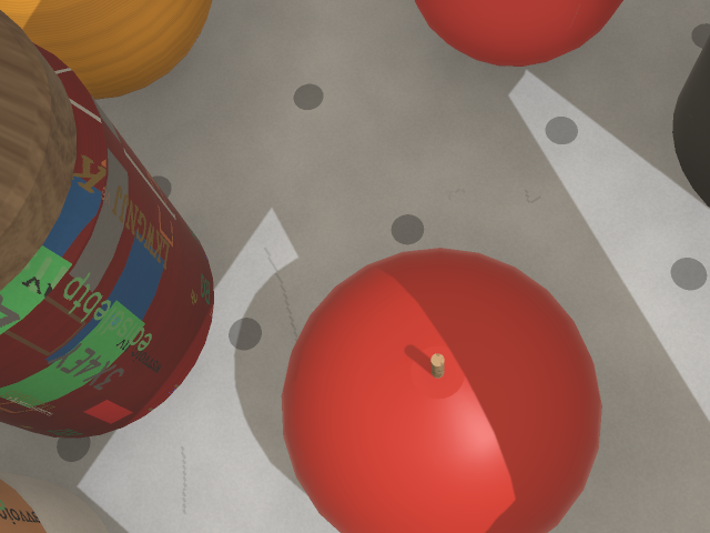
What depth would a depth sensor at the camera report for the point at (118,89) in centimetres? approx. 24.4 centimetres
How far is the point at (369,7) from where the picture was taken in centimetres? approx. 27.6 centimetres
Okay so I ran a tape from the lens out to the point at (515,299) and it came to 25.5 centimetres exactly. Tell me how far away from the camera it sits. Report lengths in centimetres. 25.5 centimetres
